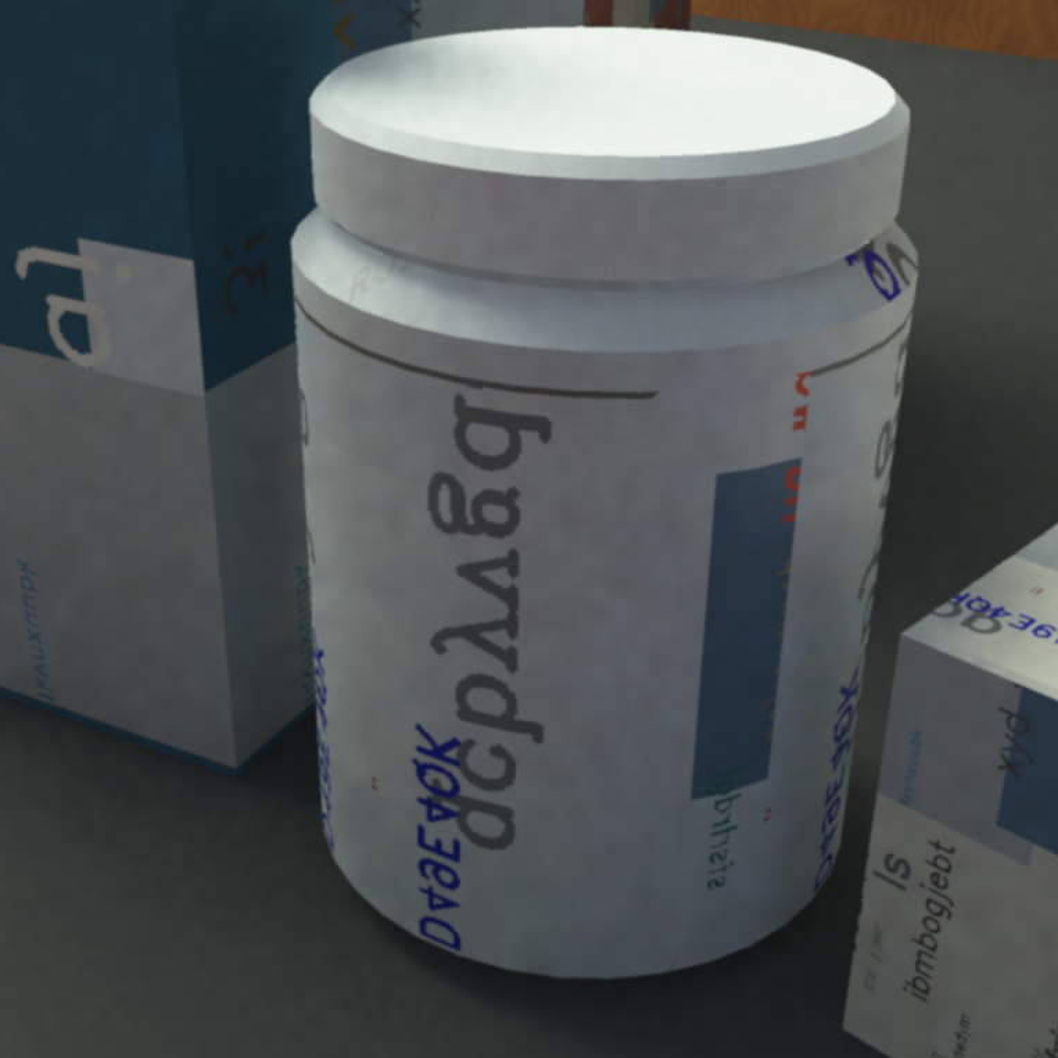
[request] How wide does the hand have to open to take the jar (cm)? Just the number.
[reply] 7.4
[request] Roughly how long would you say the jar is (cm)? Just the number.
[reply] 13
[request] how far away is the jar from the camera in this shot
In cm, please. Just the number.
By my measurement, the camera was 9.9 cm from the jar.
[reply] 9.9
